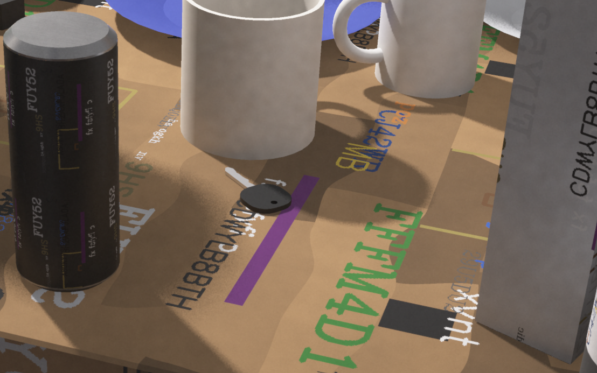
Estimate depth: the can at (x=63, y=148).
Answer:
~593 mm
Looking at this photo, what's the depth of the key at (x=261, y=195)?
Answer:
~731 mm
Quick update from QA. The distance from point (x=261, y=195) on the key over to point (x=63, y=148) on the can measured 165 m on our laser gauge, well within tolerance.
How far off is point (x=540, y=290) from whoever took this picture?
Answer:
~604 mm
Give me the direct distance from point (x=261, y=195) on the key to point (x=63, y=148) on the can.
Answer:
Roughly 165 mm. The 165 m figure must have the wrong number or unit.
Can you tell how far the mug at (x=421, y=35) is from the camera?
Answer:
~850 mm
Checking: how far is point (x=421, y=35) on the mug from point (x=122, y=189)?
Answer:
~243 mm
